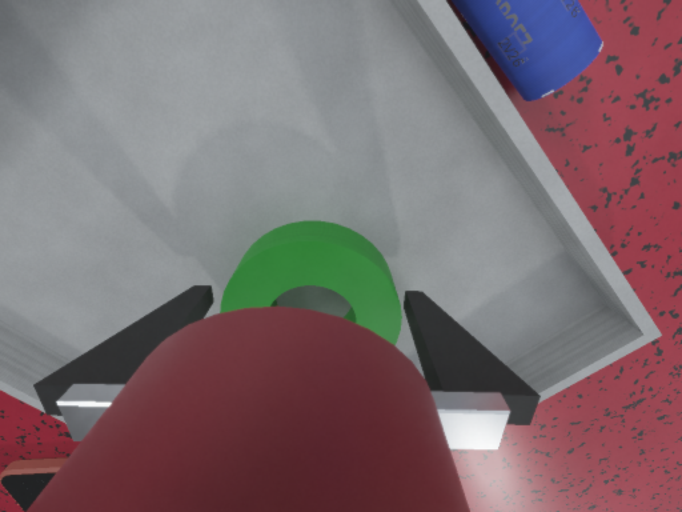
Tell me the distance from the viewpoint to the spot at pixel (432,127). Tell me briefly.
The distance from the camera to the spot at pixel (432,127) is 4.2in.
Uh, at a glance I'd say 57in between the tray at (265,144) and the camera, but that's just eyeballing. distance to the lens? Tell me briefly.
Measured from the camera, the tray at (265,144) is 4.3in away.
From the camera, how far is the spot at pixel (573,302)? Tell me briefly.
The distance from the camera to the spot at pixel (573,302) is 5.4in.
